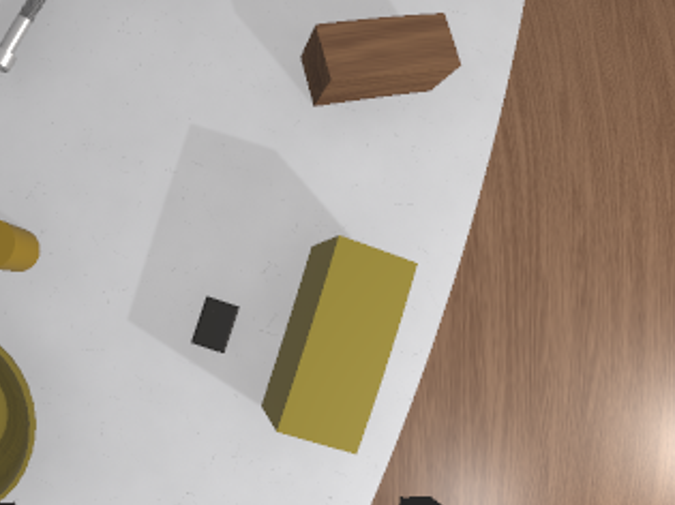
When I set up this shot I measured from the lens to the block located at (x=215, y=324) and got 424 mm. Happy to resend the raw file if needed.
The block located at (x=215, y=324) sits 424 mm from the camera.
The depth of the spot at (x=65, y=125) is 420 mm.
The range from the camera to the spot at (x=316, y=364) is 365 mm.
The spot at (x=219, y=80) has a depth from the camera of 451 mm.
